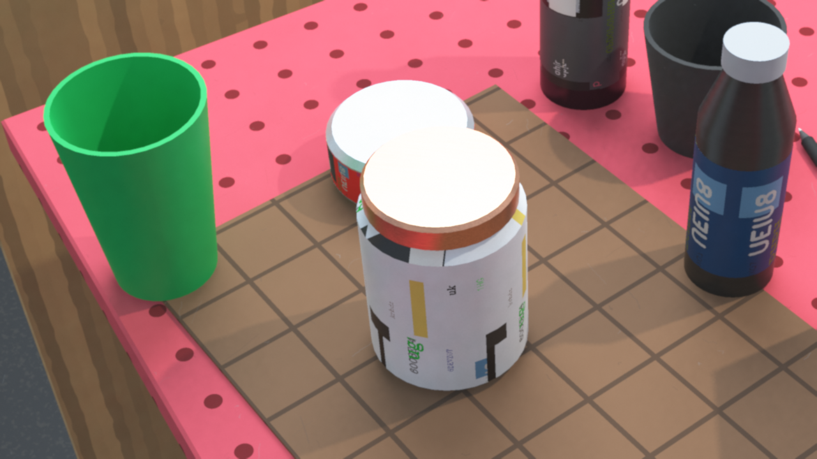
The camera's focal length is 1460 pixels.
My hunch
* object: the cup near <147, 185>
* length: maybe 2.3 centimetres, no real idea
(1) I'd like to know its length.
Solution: 13.1 centimetres
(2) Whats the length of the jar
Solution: 13 centimetres
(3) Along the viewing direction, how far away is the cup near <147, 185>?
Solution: 72.1 centimetres
